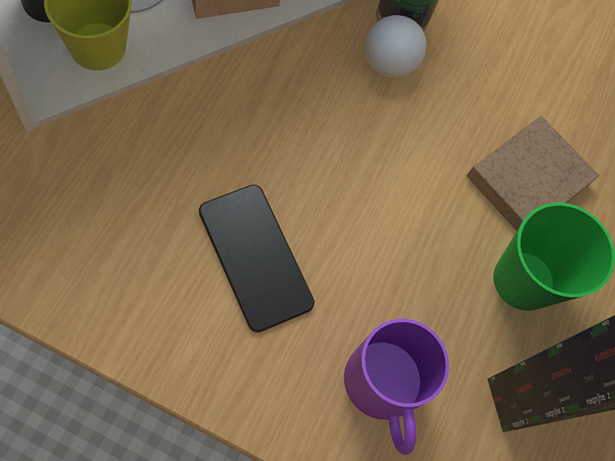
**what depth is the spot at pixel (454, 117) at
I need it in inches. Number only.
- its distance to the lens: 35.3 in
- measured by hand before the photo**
35.3

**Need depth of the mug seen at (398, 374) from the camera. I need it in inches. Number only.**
30.8

